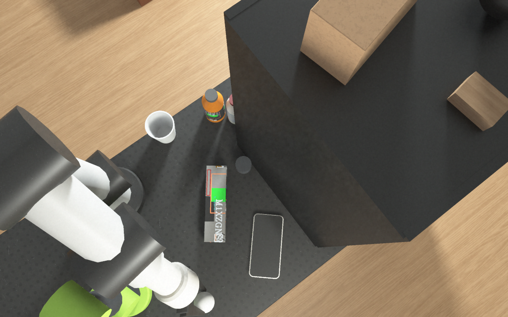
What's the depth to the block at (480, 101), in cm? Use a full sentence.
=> The distance between the lens and the block at (480, 101) is 48.6 centimeters.
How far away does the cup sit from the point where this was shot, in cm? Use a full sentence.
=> The cup sits 115.3 centimeters from the camera.
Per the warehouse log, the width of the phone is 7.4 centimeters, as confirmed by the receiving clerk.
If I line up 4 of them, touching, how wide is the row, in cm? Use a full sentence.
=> That would be 29.6 centimeters.
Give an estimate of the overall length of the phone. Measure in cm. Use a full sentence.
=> The overall length of the phone works out to 15.2 centimeters.
